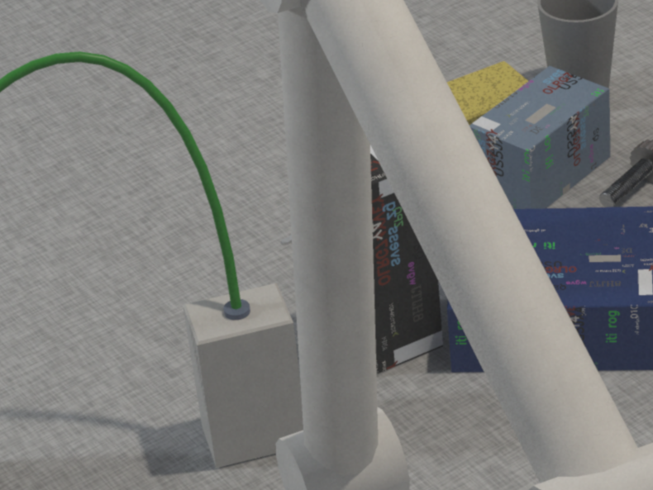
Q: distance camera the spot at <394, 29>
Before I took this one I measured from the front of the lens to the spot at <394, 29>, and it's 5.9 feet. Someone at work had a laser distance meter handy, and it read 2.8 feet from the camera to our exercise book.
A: No need to estimate: it's 5.9 feet.
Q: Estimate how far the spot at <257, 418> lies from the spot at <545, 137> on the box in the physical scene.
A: Straight line: 1.8 feet.
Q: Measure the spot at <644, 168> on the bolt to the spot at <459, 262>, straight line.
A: It comes to 4 feet.
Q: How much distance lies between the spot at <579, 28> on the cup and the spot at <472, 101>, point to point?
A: 0.6 feet
